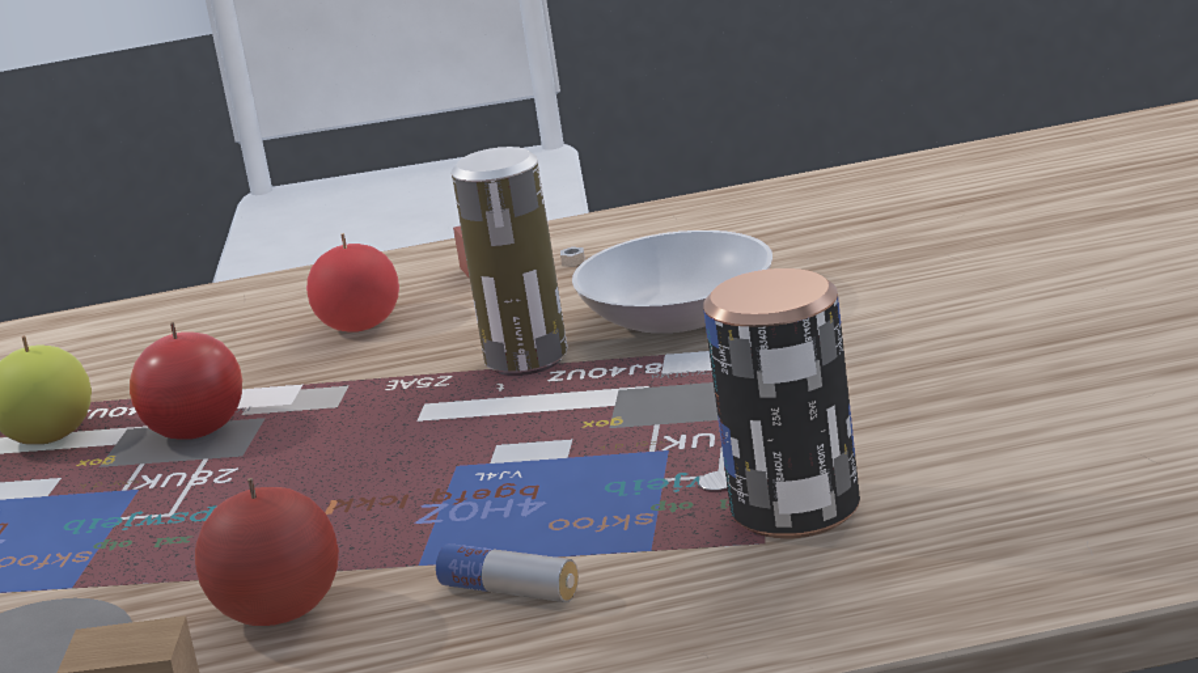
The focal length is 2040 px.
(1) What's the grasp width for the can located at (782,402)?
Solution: Approximately 6.4 cm
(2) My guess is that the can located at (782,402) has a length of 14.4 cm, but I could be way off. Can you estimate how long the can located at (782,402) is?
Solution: Approximately 13.3 cm
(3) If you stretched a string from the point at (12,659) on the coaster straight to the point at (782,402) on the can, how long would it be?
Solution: Approximately 40.2 cm
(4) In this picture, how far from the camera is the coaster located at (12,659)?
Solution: Approximately 101.3 cm
